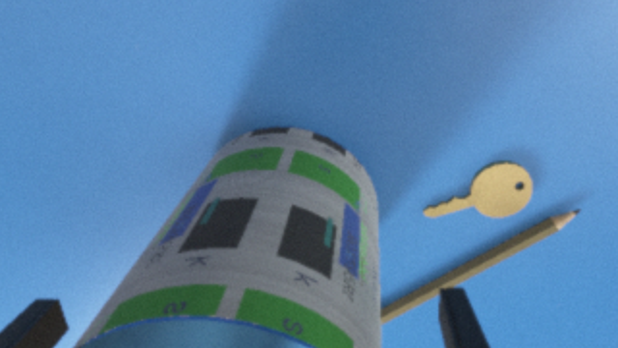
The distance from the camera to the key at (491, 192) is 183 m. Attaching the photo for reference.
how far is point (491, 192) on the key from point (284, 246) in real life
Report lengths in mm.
Approximately 107 millimetres
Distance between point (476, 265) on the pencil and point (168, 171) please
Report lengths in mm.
Approximately 136 millimetres
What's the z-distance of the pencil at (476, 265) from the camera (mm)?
Approximately 196 millimetres
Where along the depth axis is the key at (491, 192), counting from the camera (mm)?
Roughly 183 millimetres. The 183 m figure must have the wrong number or unit.
